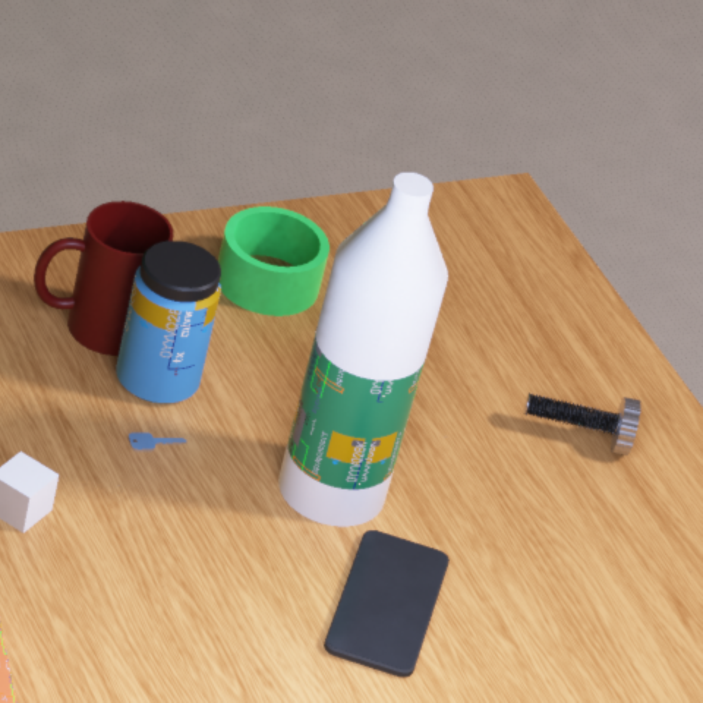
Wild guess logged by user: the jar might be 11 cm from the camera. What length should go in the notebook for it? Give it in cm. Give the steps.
Depth ≈ 261.3 cm
Endpoints: (152, 402), (187, 241)
Span in the image = √((187 - 152)² + (402 - 241)²) = 165 px
Focal length ≈ 3200 px
Actual span = depth × span in the image / focal length = 261.3 × 165 / 3200 = 13.5 cm
